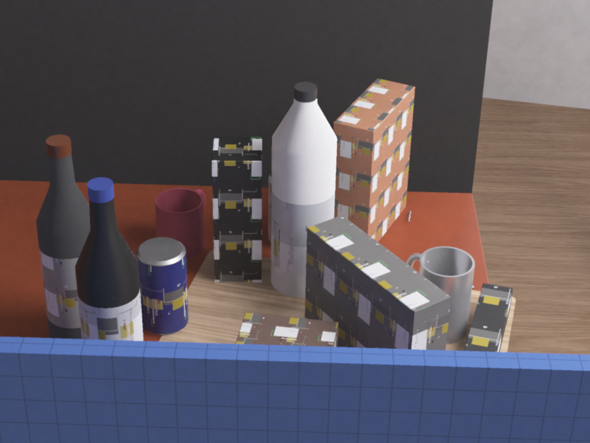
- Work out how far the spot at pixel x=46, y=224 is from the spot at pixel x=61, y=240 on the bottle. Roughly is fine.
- about 0.03 m
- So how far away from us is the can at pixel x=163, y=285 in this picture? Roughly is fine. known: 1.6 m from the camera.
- 1.6 m
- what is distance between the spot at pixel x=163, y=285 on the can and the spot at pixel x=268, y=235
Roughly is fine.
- about 0.29 m
